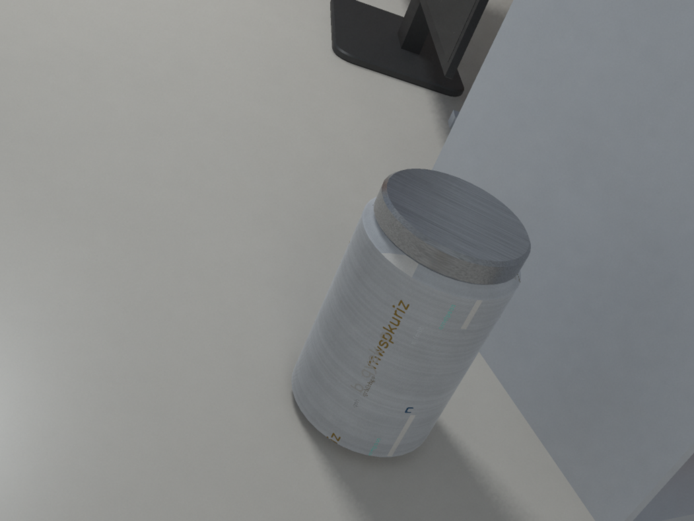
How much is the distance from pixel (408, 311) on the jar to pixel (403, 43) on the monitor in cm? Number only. 68.9
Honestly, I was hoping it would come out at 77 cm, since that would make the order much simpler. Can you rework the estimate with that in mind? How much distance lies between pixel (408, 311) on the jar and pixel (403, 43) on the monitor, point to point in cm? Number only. 68.9
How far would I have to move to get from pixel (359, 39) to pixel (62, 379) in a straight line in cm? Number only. 67.9
